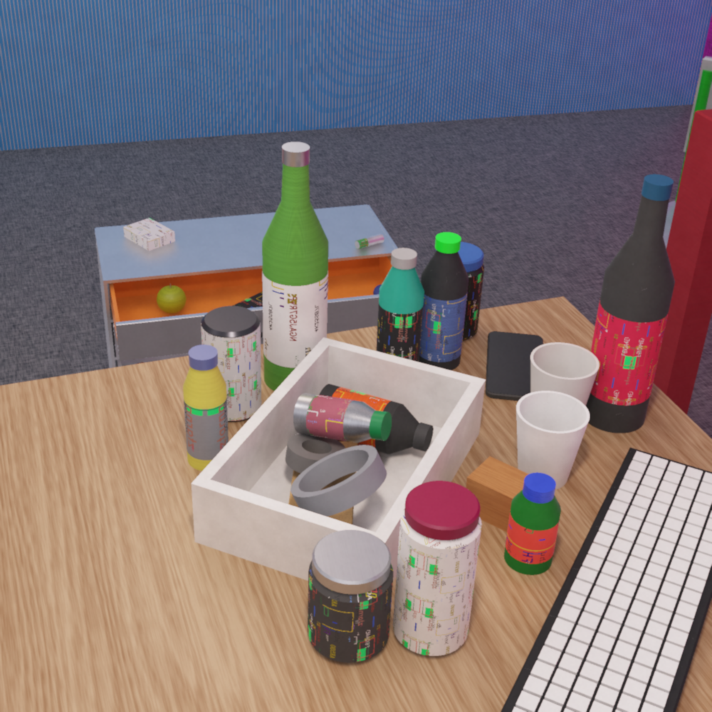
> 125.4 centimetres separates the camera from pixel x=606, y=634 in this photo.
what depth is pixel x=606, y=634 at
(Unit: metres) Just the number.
1.254
